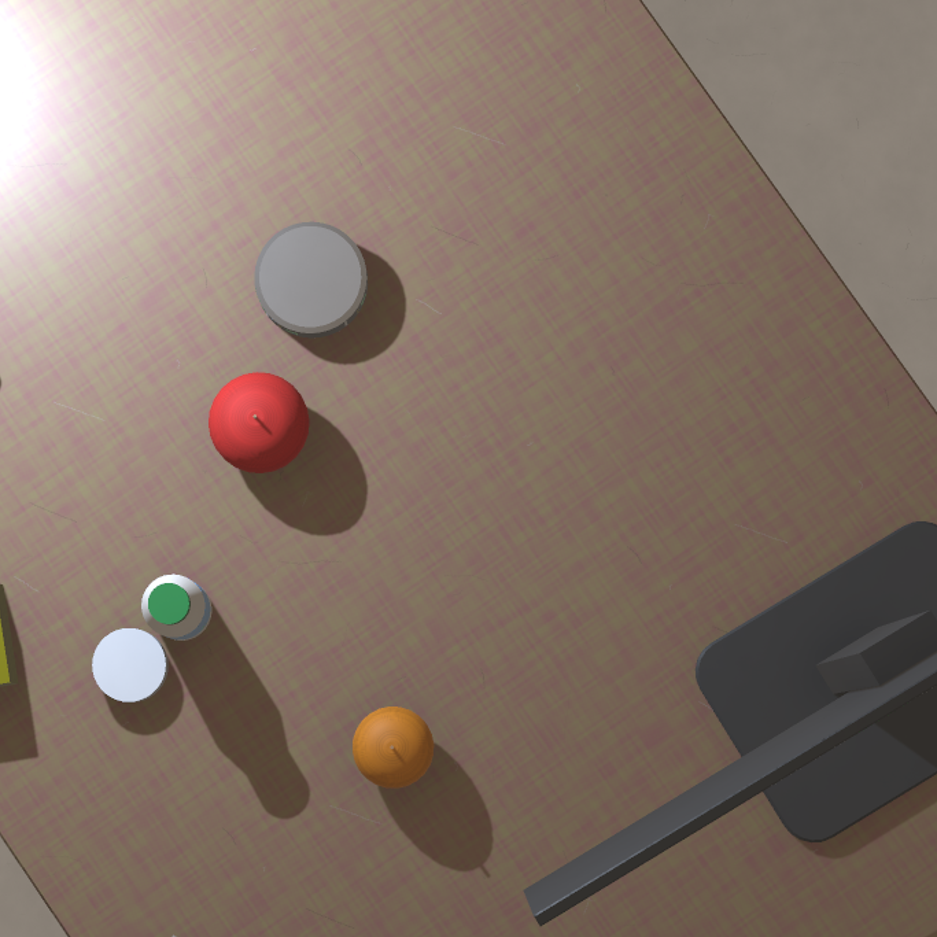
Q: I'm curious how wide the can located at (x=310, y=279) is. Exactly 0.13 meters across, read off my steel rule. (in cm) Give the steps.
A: True size ≈ 13.0 cm (your figure)
So the width is 13.0 cm.
